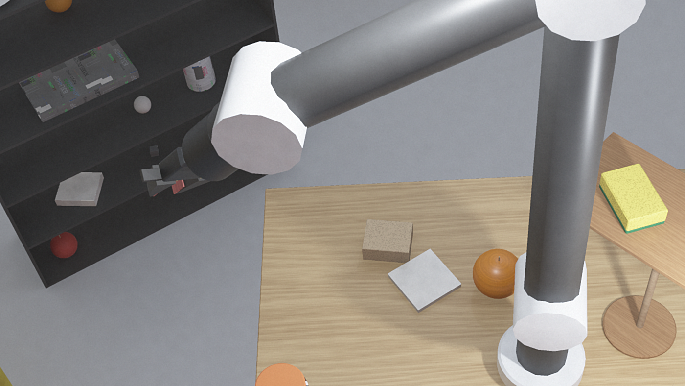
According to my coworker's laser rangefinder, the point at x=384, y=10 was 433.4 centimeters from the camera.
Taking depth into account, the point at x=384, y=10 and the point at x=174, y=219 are 131.2 centimeters apart.
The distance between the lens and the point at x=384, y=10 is 433.4 centimeters.
